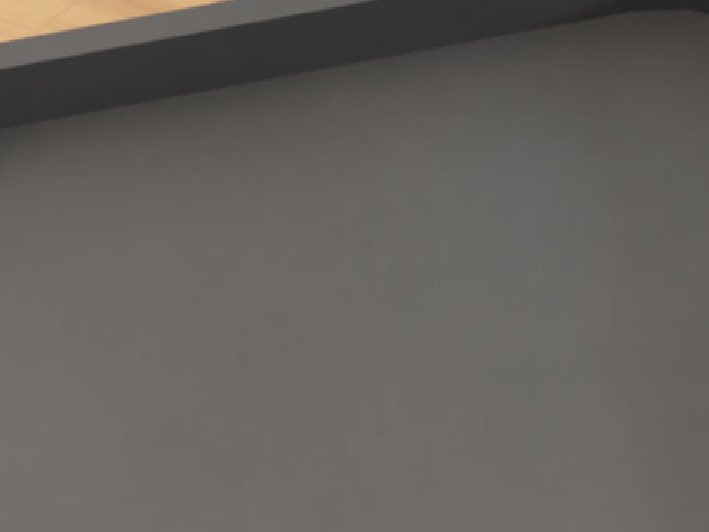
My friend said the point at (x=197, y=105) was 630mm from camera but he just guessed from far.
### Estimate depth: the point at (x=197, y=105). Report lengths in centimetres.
40.5 cm

